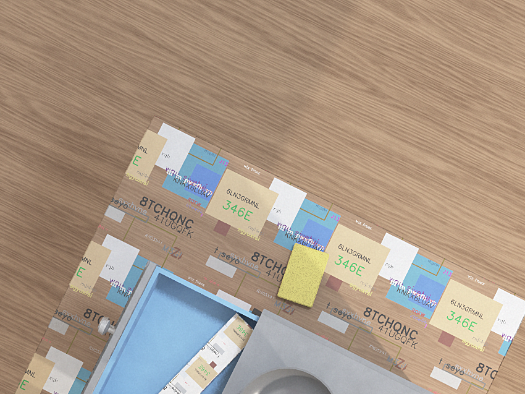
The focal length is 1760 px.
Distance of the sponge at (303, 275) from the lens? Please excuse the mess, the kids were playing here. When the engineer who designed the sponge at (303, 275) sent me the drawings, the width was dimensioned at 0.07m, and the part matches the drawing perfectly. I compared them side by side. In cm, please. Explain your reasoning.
Physical span ≈ 7.0 cm (from the question)
Edges: (286, 269), (320, 281)
Span in pixels = sqrt((320 - 286)^2 + (281 - 269)^2) = 36 px
Depth = focal length * physical span / span in pixels = 1760 * 7.0 / 36 = 342.2 cm
